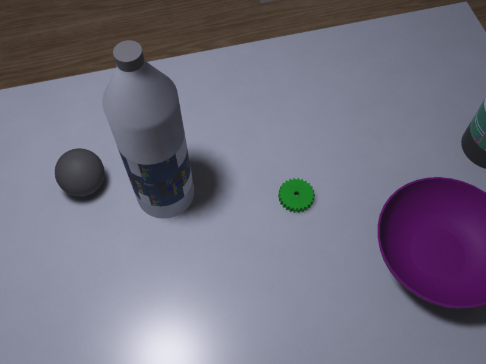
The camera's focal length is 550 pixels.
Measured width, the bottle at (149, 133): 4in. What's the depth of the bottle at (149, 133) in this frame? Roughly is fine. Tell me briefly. Depth: 30in.
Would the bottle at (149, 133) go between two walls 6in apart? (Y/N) Y
